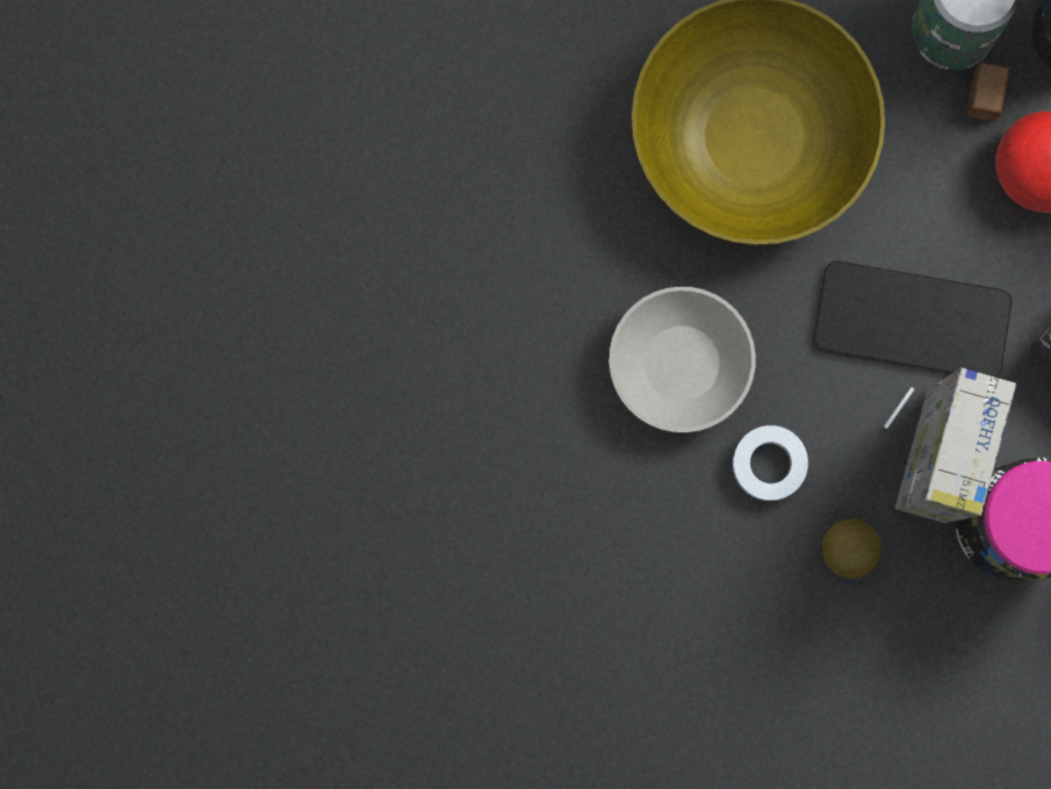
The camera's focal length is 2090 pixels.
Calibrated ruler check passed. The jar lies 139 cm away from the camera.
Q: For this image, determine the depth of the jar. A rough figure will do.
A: 139 cm
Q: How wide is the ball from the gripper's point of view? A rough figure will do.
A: around 4 cm
